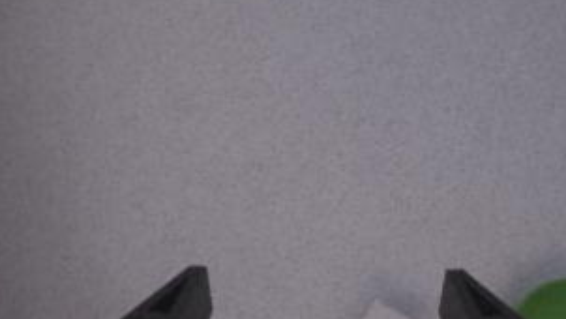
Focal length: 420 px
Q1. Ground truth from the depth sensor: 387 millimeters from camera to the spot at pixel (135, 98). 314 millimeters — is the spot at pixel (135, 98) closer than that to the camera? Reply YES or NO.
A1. NO

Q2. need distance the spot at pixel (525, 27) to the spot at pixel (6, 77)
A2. 581 millimeters

